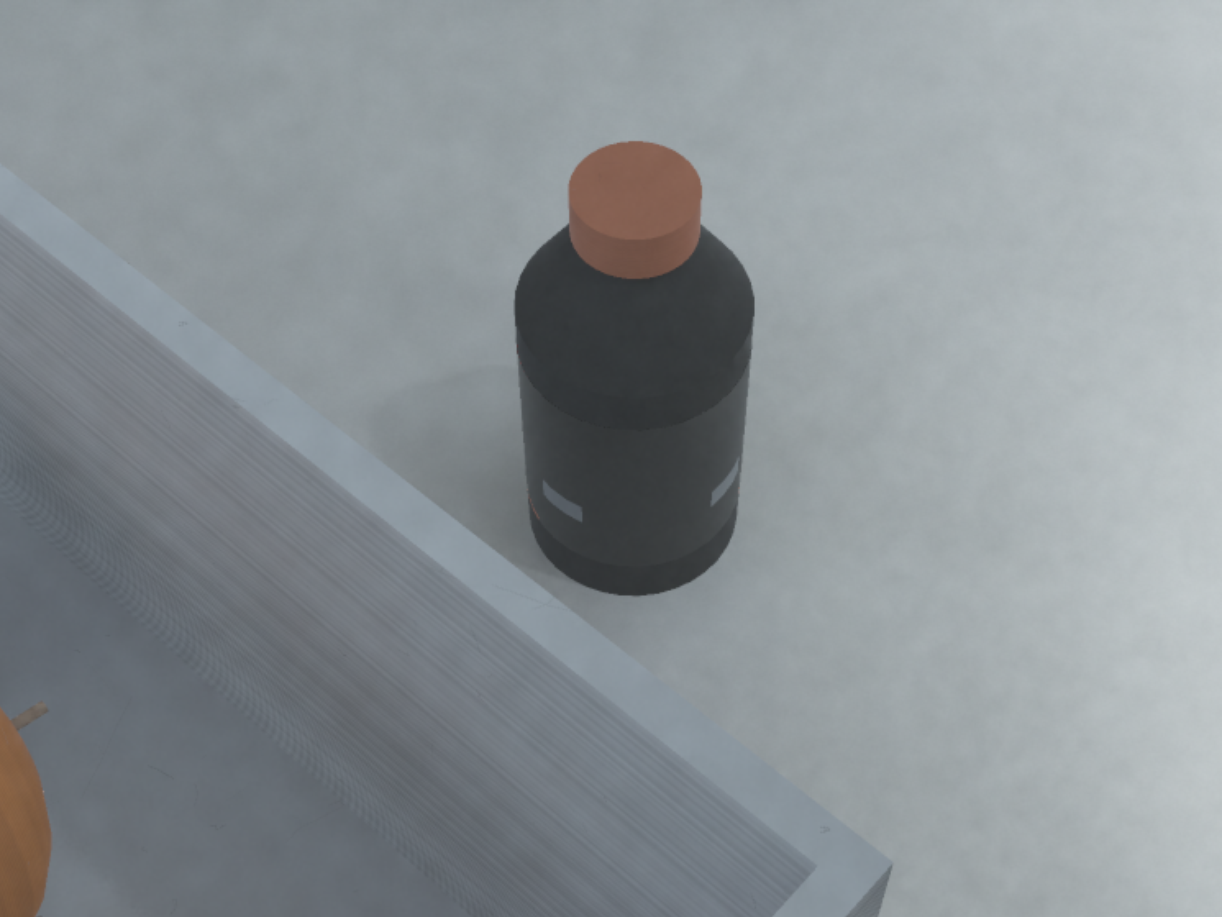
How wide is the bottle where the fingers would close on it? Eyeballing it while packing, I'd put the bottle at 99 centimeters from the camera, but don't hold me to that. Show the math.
Depth ≈ 46.4 cm
Edge pixels: (519, 368), (748, 368)
Span in the image = 748 − 519 = 229 px
Focal length ≈ 1930 px
Actual span = depth × span in the image / focal length = 46.4 × 229 / 1930 = 5.5 cm
